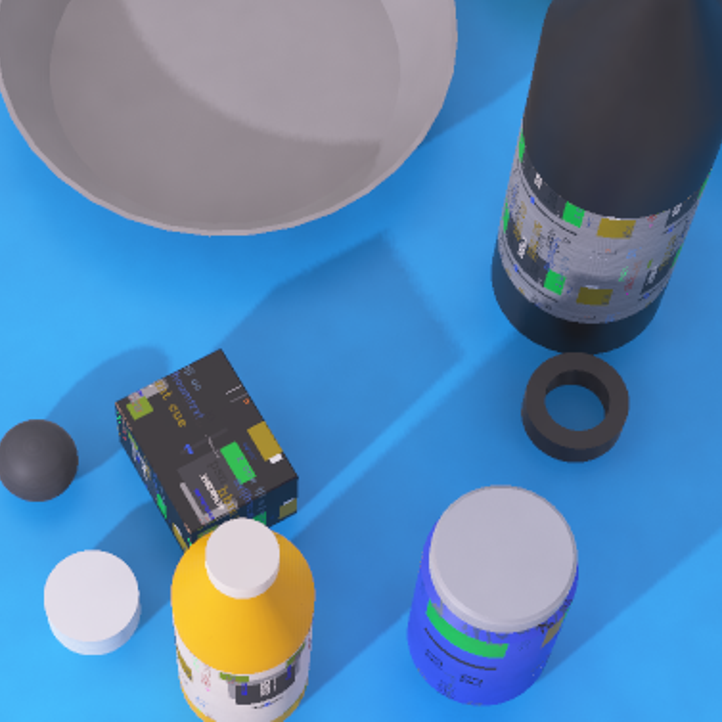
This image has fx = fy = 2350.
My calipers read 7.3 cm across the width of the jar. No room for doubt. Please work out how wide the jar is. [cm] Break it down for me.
Real size = 7.3 cm (as stated)
Answer: 7.3 cm
